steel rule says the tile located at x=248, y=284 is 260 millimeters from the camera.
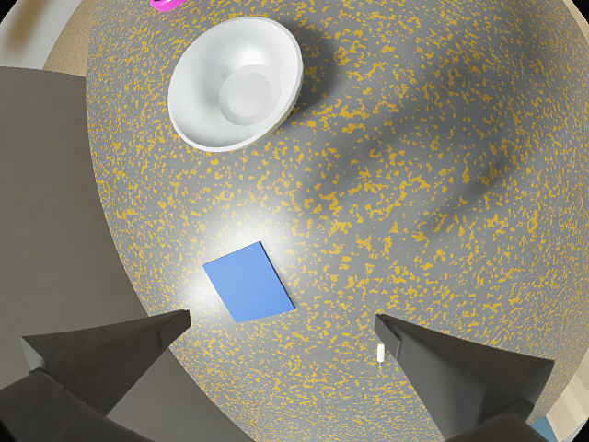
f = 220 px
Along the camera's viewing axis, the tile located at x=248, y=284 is 260 millimeters out.
